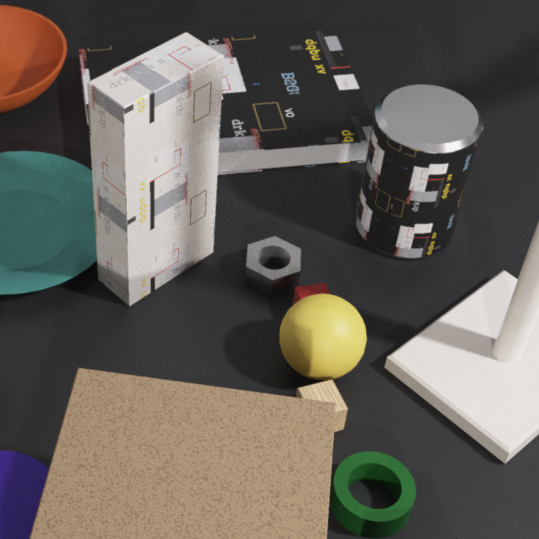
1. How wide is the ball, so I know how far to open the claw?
Approximately 5.5 cm.
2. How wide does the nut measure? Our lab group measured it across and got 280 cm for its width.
Roughly 3.8 cm. The 280 cm figure must have the wrong number or unit.
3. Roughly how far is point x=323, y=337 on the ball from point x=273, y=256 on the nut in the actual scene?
Approximately 12 cm.
